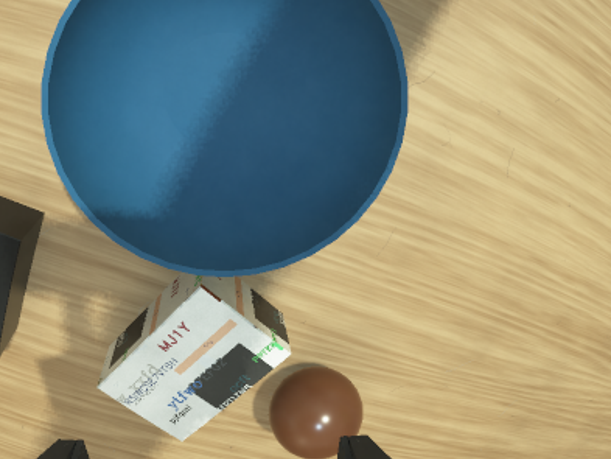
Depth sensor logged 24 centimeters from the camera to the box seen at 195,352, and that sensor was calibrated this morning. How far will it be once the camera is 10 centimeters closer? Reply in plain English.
That comes to 14 centimeters.

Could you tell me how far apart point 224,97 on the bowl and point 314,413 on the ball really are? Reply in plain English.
It comes to 17.1 centimeters.

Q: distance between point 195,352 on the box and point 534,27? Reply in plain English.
I get 25.3 centimeters.

